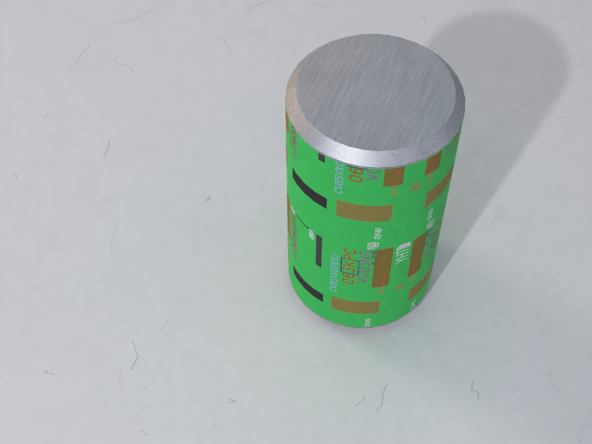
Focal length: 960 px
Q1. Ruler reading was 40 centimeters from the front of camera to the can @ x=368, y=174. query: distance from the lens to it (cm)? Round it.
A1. The depth is 40 centimeters.

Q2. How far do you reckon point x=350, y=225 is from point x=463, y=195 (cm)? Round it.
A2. 15 centimeters

